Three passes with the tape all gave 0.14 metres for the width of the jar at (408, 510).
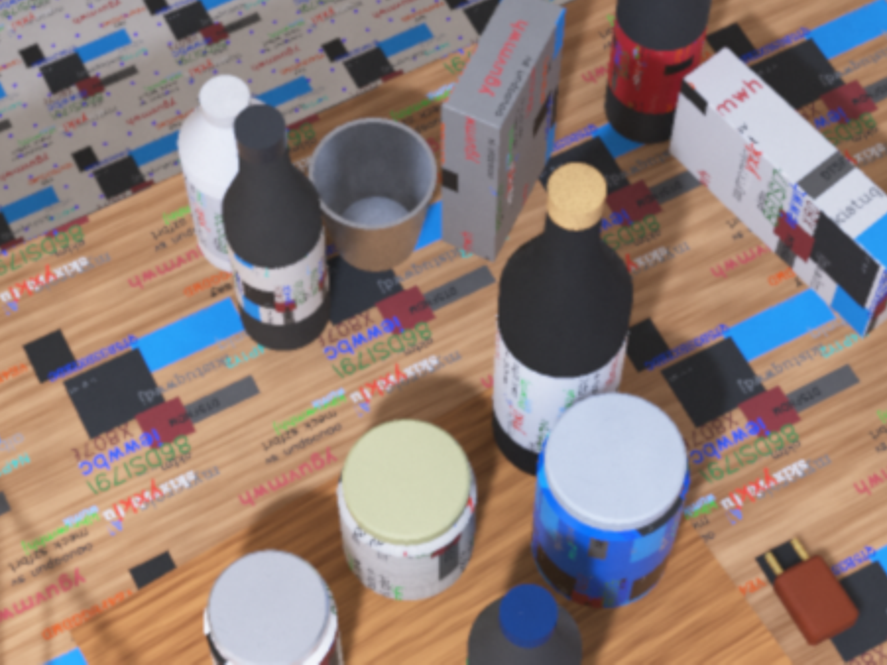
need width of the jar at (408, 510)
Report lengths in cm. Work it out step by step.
True span = 14.0 cm, as given
Answer: 14.0 cm
